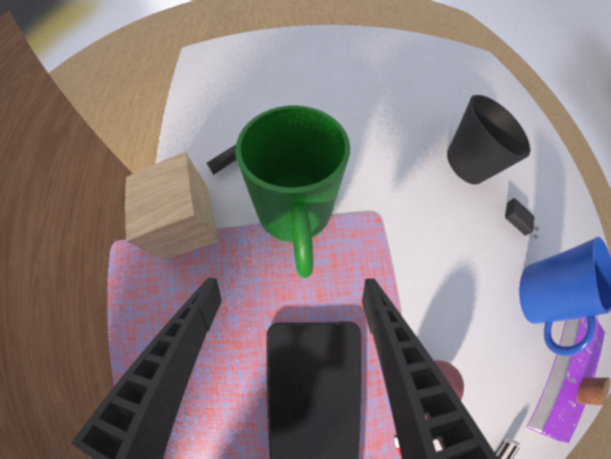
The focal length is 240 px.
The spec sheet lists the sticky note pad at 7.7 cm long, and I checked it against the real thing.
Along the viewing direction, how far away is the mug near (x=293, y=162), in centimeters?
19.9 cm
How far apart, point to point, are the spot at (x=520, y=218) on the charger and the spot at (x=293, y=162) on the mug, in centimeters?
26 cm
